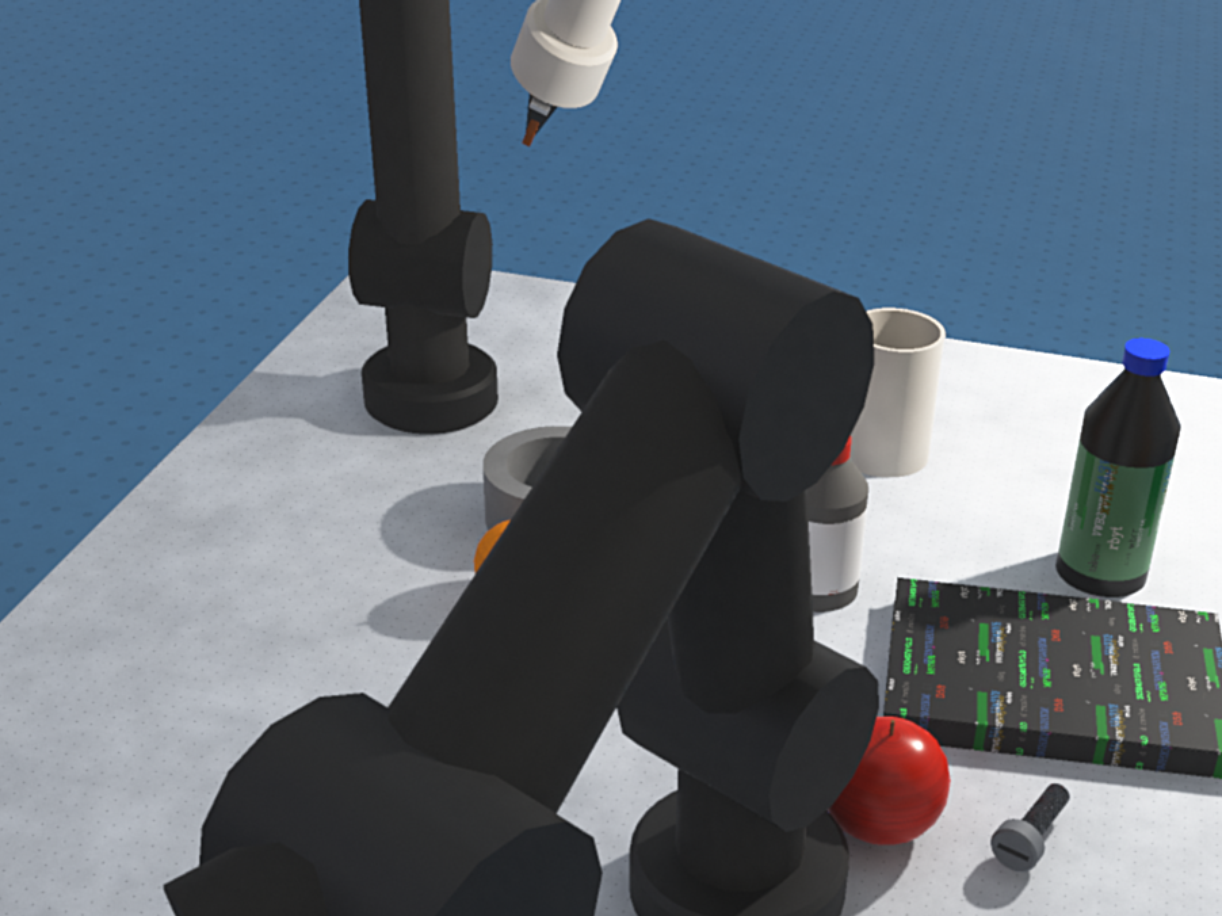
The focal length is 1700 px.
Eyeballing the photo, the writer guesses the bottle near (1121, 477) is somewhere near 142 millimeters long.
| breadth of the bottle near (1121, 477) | 65 millimeters. |
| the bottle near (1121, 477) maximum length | 190 millimeters. |
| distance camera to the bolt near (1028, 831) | 986 millimeters. |
